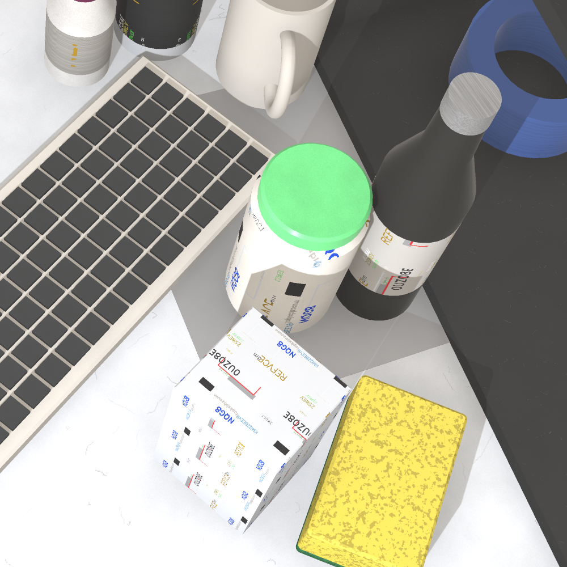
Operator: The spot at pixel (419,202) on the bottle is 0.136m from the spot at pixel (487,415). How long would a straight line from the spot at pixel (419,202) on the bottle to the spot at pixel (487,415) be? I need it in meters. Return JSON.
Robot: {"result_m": 0.136}
